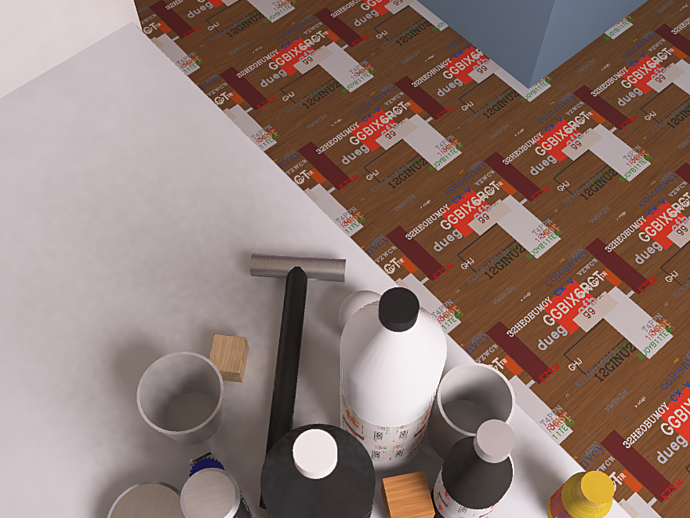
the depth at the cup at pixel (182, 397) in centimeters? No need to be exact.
Maybe 90 cm.
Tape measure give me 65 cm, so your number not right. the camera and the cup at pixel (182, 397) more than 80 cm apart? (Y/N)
N
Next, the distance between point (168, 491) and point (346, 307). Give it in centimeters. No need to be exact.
Straight line: 19 cm.
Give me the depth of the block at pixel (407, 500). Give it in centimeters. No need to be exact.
That's 58 cm.
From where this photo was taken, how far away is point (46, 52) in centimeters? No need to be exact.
Depth: 80 cm.
